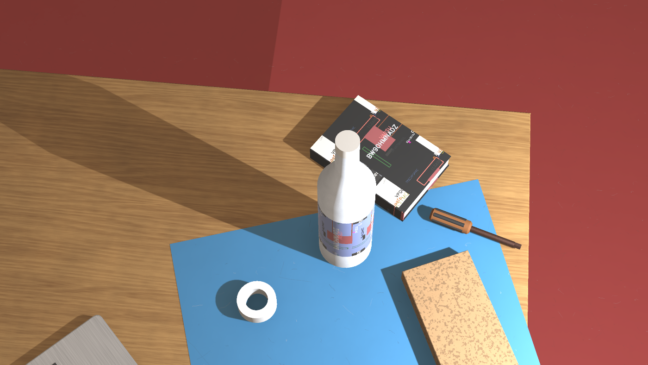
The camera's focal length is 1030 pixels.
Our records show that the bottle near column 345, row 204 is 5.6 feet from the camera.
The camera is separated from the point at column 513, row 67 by 11.2 feet.
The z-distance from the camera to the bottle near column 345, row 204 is 5.6 feet.
